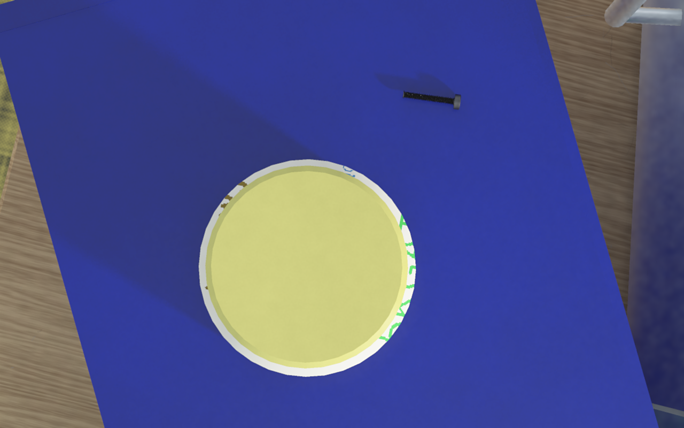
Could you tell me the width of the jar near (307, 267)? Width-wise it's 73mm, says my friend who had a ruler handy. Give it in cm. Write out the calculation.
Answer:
Real span = 7.3 cm, as given
Answer: 7.3 cm
